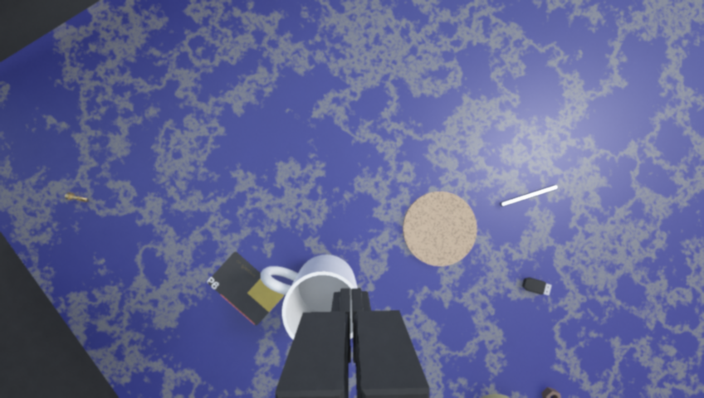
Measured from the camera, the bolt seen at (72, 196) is 39 cm away.
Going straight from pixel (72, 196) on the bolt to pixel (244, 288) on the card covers 24 cm.
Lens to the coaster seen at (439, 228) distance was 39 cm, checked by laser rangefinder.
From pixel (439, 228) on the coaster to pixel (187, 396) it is 37 cm.
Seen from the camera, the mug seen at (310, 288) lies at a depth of 38 cm.
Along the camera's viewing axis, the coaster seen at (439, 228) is 39 cm out.
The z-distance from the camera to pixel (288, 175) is 39 cm.
